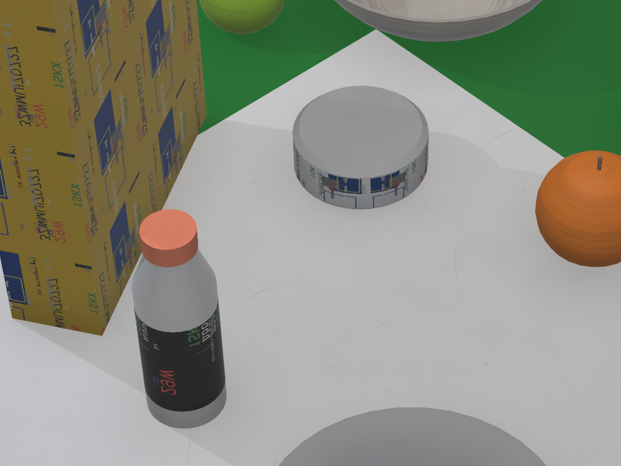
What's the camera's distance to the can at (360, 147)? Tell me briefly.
About 122.7 centimeters from the camera.
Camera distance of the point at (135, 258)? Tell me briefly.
Maybe 120.6 centimeters.
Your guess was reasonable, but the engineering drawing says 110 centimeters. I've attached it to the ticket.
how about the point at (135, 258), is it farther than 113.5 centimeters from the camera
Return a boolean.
False
